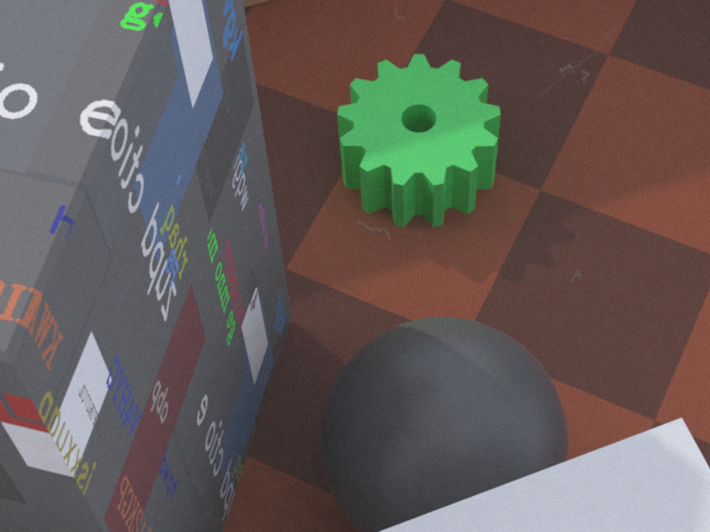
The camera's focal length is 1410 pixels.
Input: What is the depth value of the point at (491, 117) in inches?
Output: 10.5
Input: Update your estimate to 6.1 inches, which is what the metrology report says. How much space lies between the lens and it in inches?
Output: 6.1
